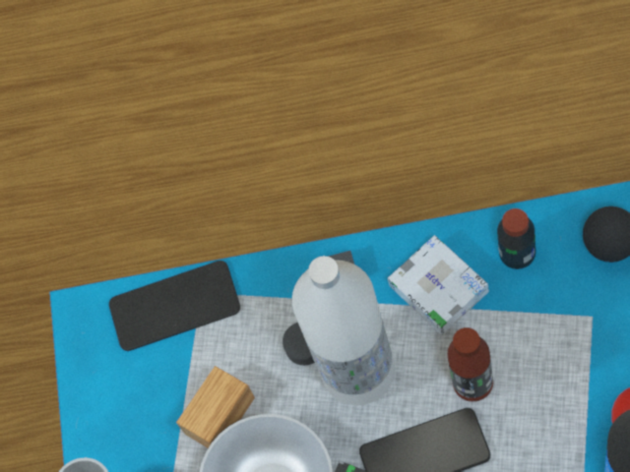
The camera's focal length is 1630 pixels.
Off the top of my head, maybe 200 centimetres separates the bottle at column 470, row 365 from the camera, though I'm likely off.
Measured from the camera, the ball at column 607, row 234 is 190 centimetres away.
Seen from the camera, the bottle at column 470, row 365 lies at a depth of 181 centimetres.
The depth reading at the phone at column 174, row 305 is 200 centimetres.
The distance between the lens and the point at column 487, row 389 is 189 centimetres.
